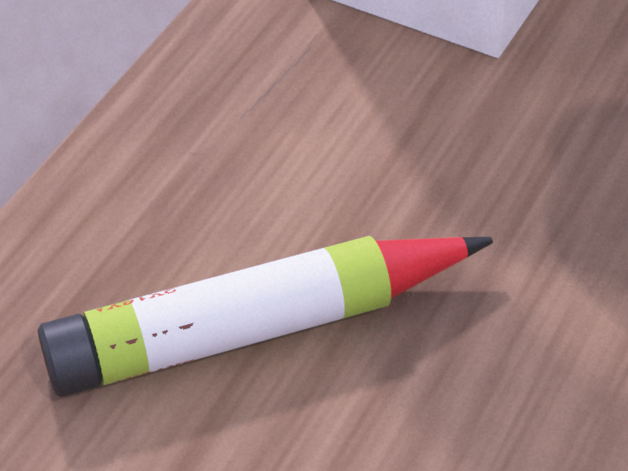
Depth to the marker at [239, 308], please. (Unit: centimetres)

About 31.7 cm

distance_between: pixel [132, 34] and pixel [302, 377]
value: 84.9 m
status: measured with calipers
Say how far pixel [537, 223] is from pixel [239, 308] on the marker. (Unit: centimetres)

About 7.7 cm

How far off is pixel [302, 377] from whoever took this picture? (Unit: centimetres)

About 32.3 cm

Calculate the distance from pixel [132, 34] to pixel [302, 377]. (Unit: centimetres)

84.9 m can't be right. It looks like about 84.9 cm.

